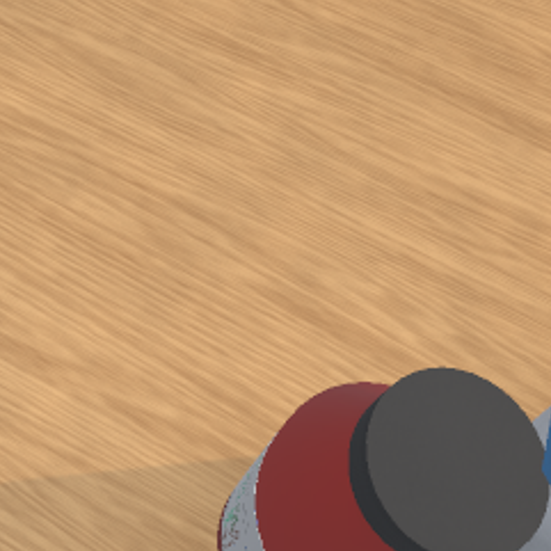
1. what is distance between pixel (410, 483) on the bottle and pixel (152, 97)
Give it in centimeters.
24.3
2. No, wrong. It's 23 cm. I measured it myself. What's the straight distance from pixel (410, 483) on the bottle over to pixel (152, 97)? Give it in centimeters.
23
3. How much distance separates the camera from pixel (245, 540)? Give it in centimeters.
20.6
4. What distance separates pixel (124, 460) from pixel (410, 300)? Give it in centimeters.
11.7
